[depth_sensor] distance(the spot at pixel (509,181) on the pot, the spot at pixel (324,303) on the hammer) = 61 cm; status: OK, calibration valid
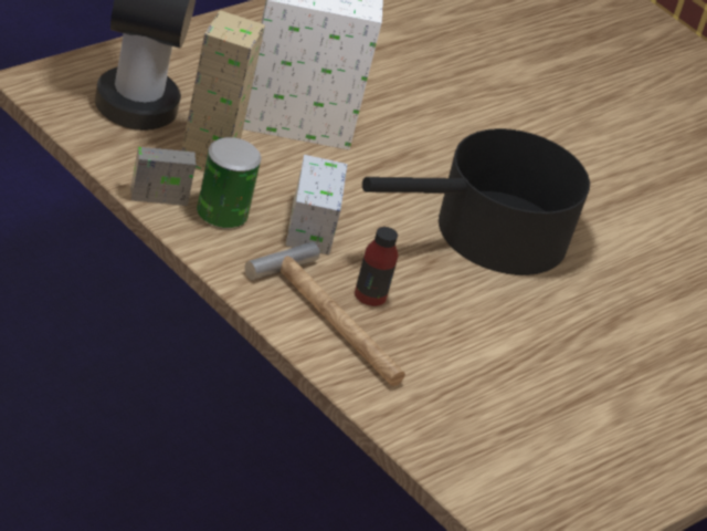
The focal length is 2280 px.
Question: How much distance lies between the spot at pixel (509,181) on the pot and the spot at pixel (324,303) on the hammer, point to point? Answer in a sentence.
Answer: I get 61 cm.

